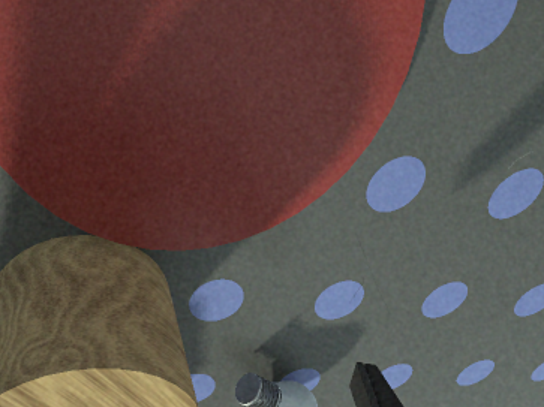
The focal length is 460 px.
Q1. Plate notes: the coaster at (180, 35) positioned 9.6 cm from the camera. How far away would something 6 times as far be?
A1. That comes to 57.6 cm.

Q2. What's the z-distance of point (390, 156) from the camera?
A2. 13.6 cm.

